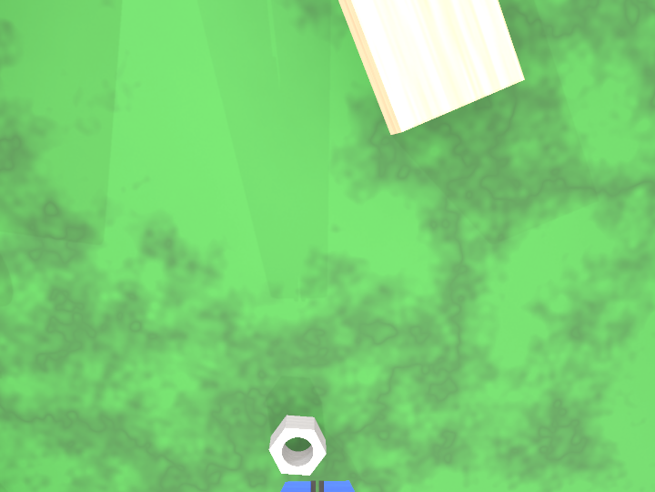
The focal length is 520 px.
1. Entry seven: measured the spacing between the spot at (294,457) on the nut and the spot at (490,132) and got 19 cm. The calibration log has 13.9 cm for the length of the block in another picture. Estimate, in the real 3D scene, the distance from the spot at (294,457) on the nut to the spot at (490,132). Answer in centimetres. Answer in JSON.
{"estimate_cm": 19}
